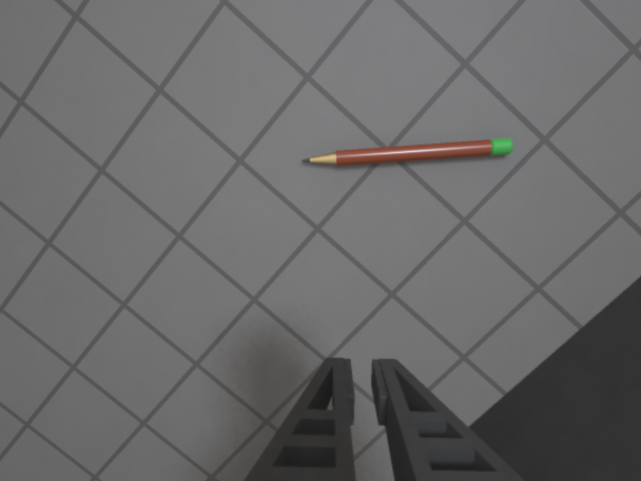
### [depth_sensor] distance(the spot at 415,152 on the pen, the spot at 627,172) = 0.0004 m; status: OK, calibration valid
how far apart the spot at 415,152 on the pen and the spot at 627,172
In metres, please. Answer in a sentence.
That 0.0004 m doesn't fit this picture. I'd estimate 0.11 m.

